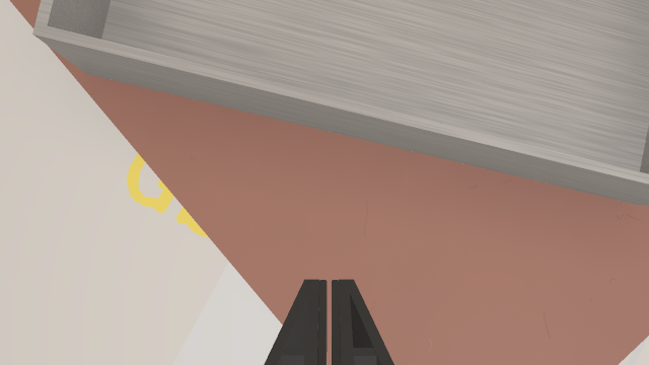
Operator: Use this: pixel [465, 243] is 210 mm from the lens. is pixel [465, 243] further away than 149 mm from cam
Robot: Yes
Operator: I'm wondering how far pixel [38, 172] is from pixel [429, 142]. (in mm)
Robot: 127
